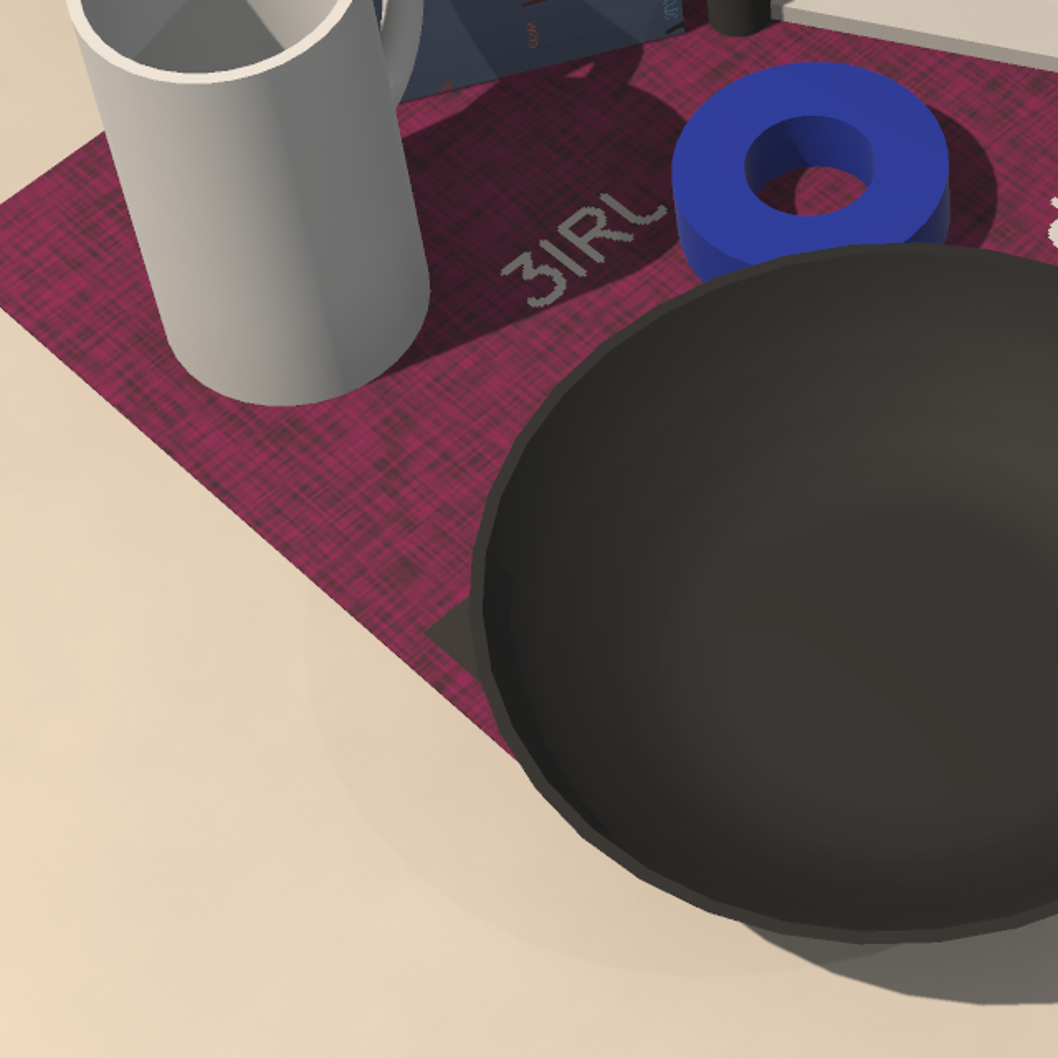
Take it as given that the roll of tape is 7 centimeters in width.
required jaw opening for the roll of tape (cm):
7
